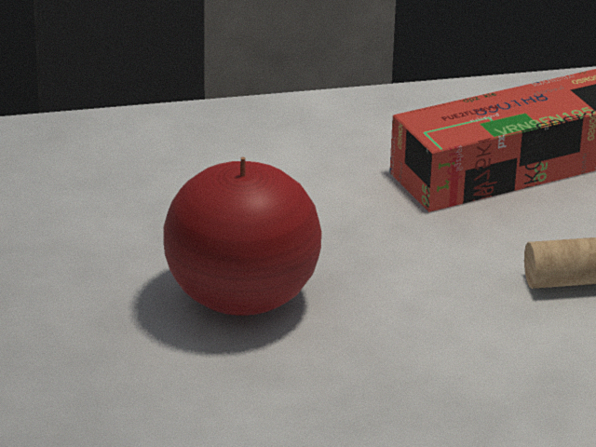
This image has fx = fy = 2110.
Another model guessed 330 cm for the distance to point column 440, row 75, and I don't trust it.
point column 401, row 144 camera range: 120.3 cm
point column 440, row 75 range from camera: 303.5 cm
